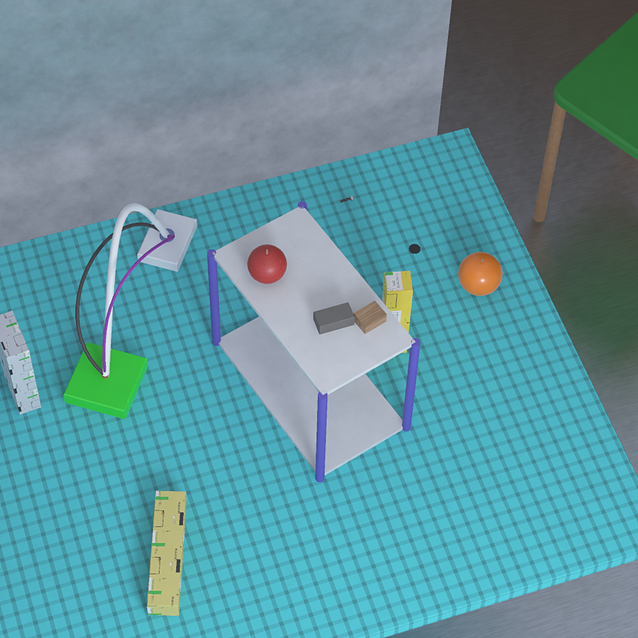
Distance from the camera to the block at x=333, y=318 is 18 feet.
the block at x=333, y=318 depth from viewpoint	18 feet
